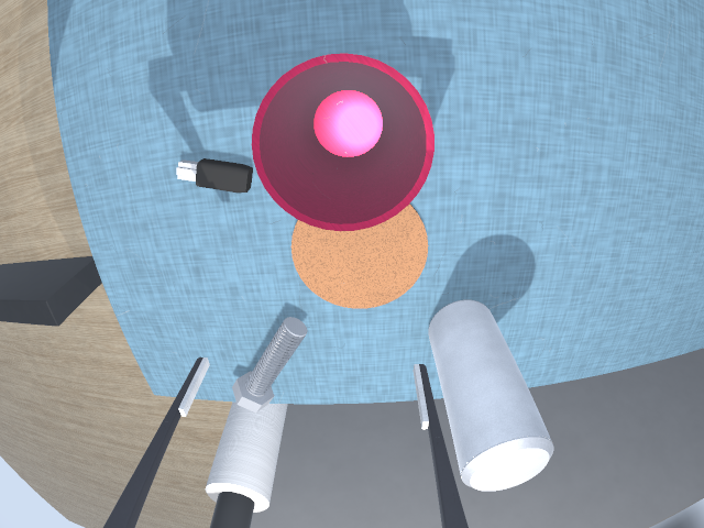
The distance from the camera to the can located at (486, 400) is 0.175 m.
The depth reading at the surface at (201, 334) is 0.285 m.
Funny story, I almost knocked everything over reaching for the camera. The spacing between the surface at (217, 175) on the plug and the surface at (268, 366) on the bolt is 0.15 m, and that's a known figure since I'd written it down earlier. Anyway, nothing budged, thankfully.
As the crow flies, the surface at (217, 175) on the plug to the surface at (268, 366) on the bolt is 0.15 m.
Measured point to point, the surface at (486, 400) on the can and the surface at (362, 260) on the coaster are 0.124 m apart.
